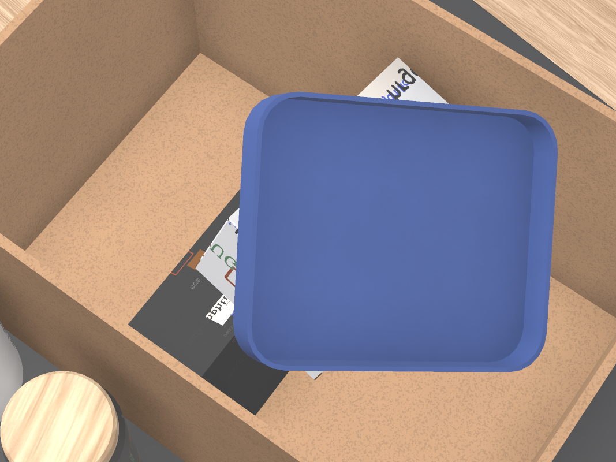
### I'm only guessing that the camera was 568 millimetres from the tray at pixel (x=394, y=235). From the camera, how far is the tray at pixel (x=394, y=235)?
The z-distance from the camera to the tray at pixel (x=394, y=235) is 687 millimetres.

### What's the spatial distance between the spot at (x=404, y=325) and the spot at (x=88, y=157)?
The spot at (x=404, y=325) and the spot at (x=88, y=157) are 314 millimetres apart.

